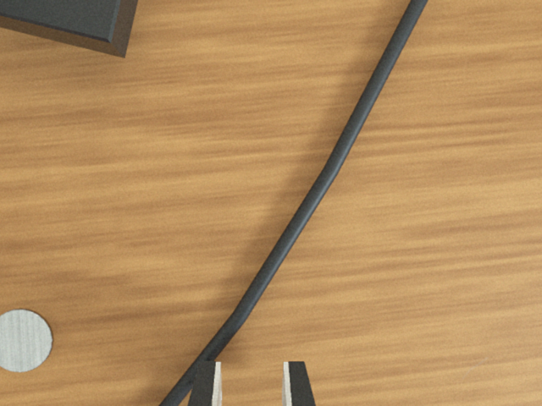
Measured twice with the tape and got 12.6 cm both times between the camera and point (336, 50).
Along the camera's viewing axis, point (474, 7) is 12.8 cm out.
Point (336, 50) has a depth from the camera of 12.6 cm.
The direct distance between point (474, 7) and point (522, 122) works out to 3.1 cm.
